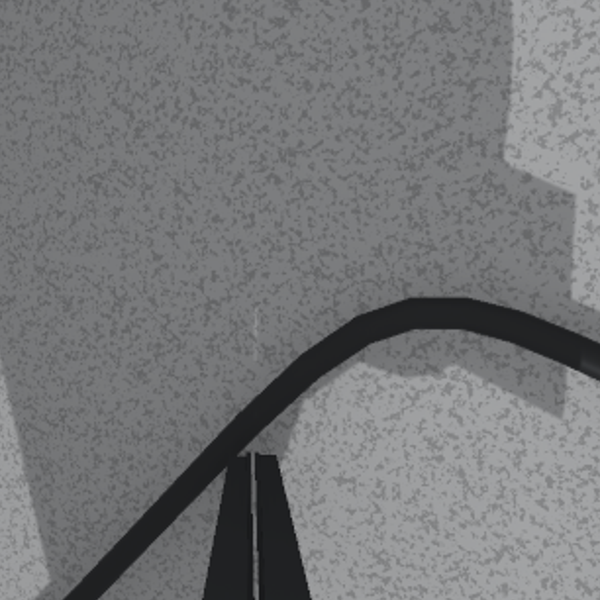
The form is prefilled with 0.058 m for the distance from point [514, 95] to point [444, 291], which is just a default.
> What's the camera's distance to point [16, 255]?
0.169 m
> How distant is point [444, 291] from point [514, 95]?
0.036 m
